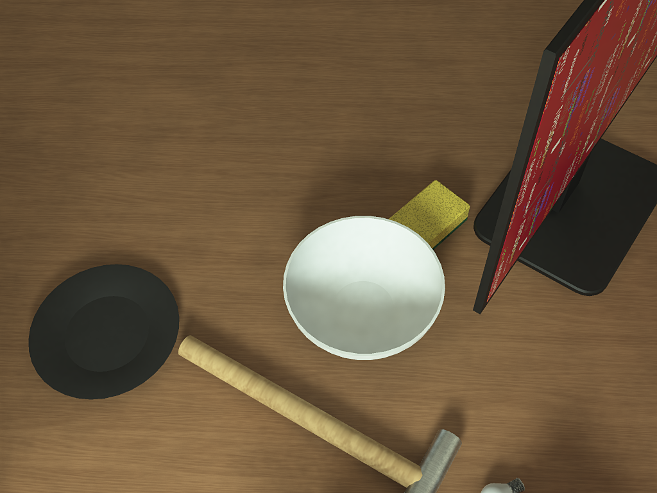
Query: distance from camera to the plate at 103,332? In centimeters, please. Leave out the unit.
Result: 88.7
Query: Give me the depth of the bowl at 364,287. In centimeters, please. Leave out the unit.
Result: 91
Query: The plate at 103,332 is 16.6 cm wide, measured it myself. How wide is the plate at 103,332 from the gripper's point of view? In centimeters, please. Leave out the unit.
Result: 16.6
